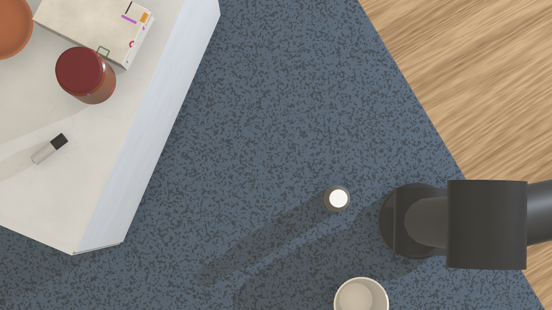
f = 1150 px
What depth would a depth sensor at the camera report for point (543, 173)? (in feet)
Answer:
8.8 feet
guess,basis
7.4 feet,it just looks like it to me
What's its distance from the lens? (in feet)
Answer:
8.8 feet
